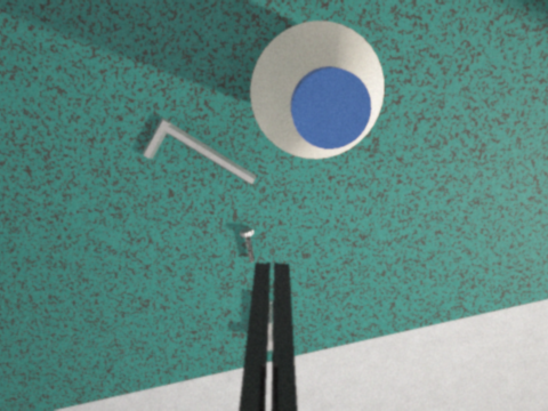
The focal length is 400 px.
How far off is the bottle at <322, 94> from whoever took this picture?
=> 15 cm
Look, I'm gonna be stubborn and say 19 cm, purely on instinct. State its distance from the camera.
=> 15 cm
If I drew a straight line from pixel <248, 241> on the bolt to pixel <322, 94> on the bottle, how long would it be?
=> 23 cm
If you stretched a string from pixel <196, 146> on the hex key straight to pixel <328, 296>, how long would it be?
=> 19 cm
